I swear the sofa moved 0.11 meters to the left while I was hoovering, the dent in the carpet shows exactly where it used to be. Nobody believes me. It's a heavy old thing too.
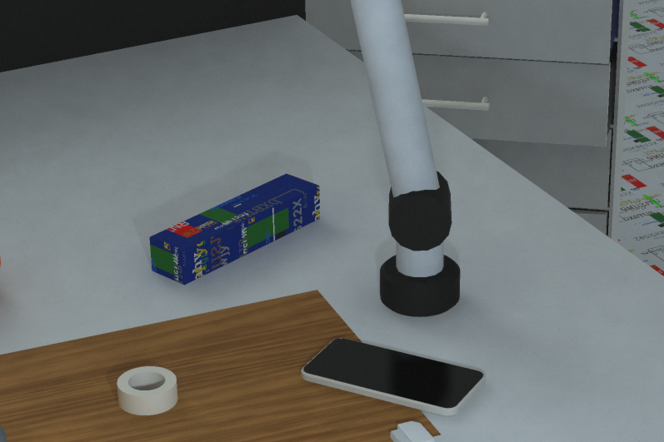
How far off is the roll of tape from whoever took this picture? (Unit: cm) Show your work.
Physical span ≈ 5.0 cm
Endpoints: (117, 390), (177, 390)
Apparent span = 177 − 117 = 60 px
Focal length ≈ 2050 px
Distance = focal length × physical span ÷ apparent span = 2050 × 5.0 ÷ 60 = 170.8 cm
